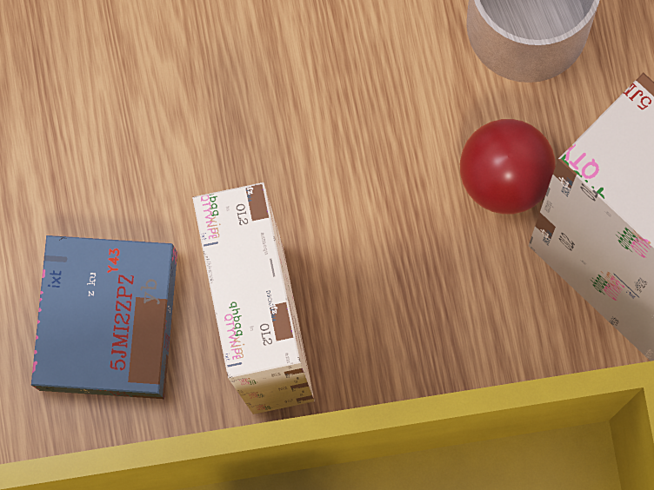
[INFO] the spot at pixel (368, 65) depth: 121 cm.
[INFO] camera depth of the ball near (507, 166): 114 cm.
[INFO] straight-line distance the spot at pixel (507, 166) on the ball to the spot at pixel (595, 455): 17 cm.
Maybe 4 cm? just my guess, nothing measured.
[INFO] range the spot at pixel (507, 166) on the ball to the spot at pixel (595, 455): 17 cm.
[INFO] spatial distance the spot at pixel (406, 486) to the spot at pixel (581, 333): 13 cm.
